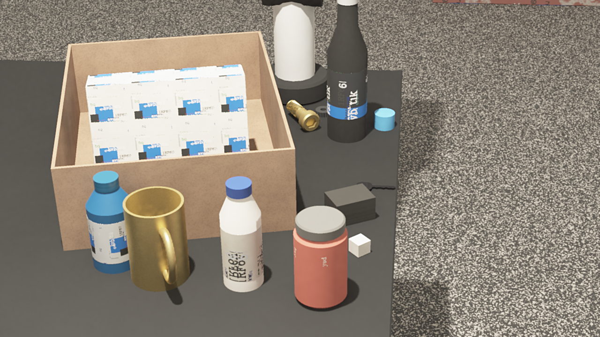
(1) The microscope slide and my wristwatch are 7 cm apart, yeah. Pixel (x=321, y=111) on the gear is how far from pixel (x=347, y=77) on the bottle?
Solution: 14.1 cm
